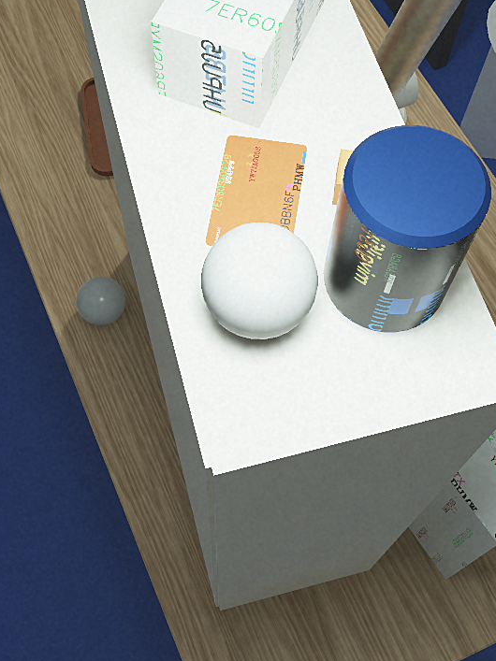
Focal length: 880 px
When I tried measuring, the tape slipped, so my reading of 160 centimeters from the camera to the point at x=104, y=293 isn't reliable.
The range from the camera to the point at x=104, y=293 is 114.7 centimeters.
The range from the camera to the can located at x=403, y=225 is 43 centimeters.
